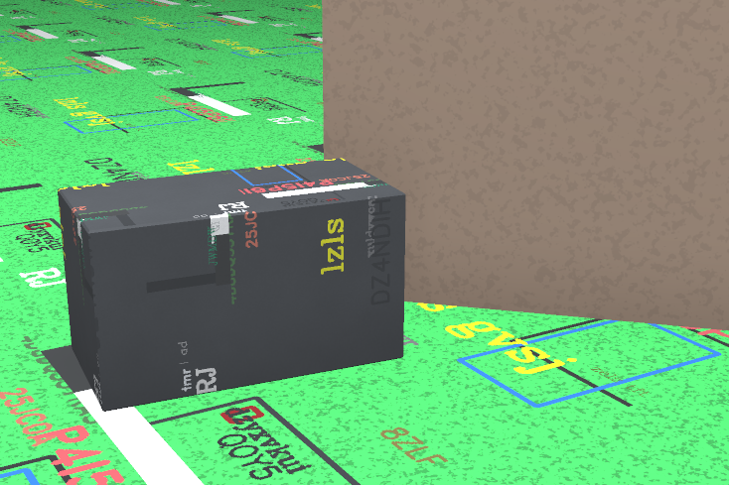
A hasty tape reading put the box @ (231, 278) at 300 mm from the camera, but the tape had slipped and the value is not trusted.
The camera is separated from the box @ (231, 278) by 424 mm.
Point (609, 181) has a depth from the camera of 490 mm.
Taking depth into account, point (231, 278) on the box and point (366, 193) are 64 mm apart.
